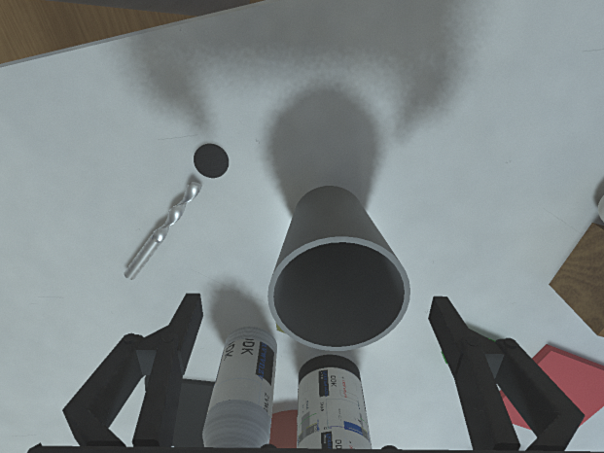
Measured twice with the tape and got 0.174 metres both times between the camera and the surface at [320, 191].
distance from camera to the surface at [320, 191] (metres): 0.174
